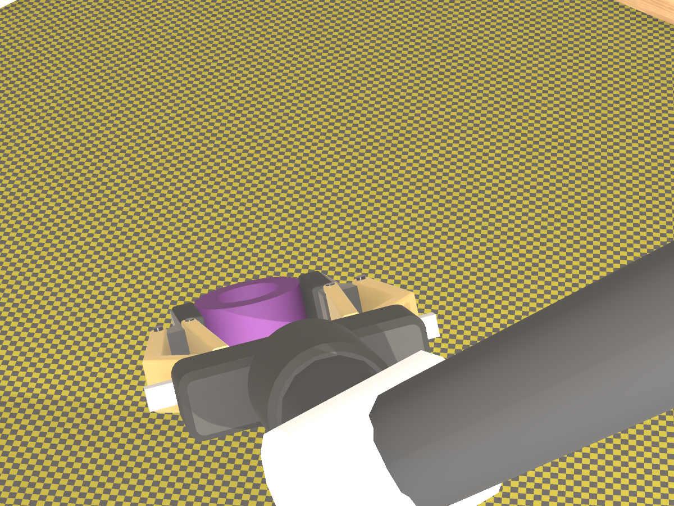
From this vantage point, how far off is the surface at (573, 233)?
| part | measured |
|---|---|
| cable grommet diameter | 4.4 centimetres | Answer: 275.6 centimetres
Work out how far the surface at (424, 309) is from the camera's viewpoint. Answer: 261.6 centimetres
